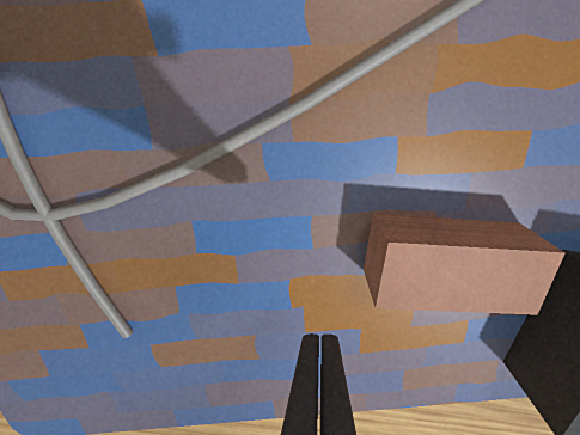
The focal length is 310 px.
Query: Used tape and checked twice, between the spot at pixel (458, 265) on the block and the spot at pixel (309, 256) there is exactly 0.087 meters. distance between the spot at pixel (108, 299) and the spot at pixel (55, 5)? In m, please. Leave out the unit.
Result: 0.162
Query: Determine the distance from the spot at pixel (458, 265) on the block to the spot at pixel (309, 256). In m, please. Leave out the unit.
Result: 0.087
